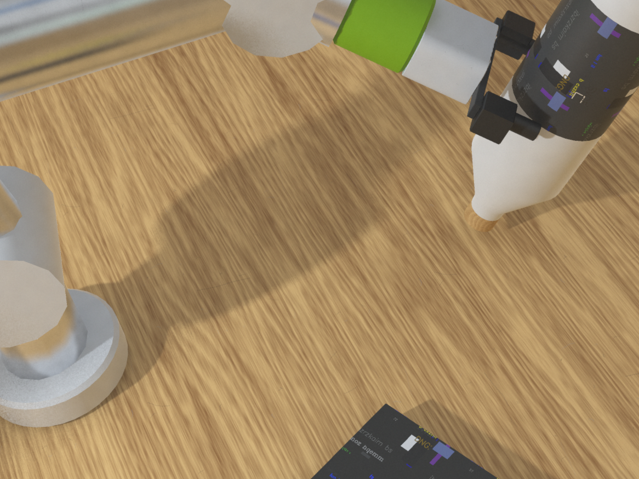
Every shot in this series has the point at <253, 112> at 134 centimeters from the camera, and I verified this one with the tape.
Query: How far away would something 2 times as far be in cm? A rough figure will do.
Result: 268
